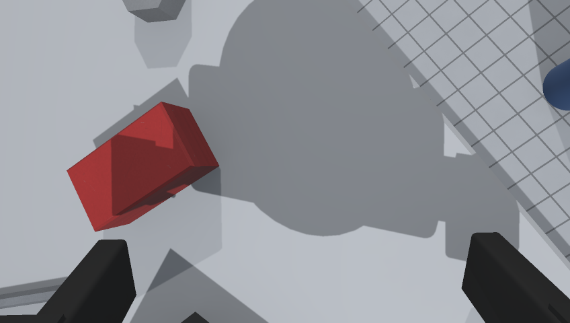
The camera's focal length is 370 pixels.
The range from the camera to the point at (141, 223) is 16.9 centimeters.
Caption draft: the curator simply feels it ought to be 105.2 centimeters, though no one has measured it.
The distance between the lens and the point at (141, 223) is 16.9 centimeters.
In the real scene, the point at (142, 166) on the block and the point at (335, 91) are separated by 8.1 centimeters, point to point.
